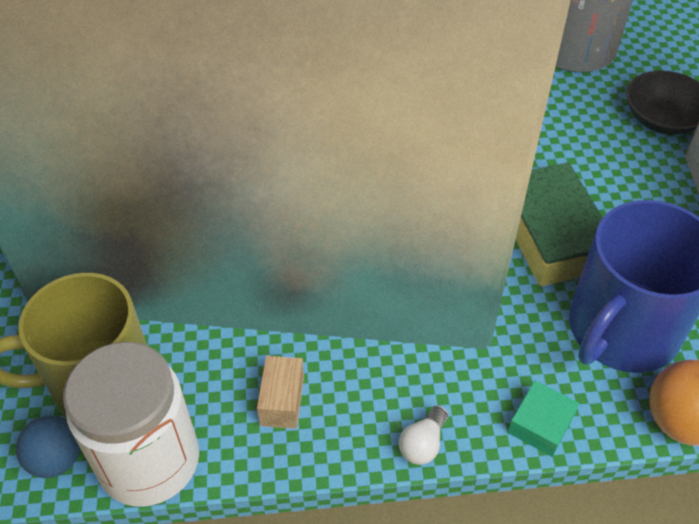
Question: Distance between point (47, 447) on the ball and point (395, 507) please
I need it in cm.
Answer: 75.4 centimeters.

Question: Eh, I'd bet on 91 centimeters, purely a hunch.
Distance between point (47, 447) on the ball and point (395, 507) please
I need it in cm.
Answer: 75.4 centimeters.

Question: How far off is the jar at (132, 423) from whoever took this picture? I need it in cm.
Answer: 52.2 centimeters.

